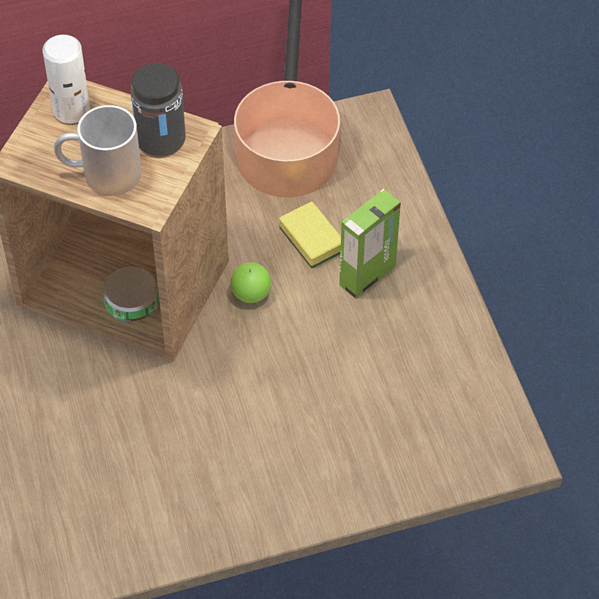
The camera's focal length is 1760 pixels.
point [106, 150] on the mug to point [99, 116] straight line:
0.08 meters
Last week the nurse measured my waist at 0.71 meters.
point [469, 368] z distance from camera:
2.66 meters
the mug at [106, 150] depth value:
2.35 meters
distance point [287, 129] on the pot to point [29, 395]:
0.65 meters
